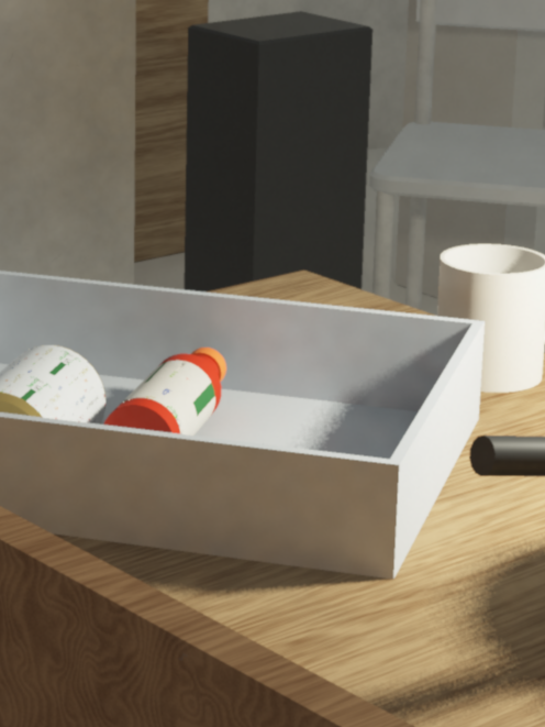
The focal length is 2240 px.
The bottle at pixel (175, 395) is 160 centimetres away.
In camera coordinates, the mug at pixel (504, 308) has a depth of 176.3 centimetres.
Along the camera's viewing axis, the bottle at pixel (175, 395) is 160 centimetres out.
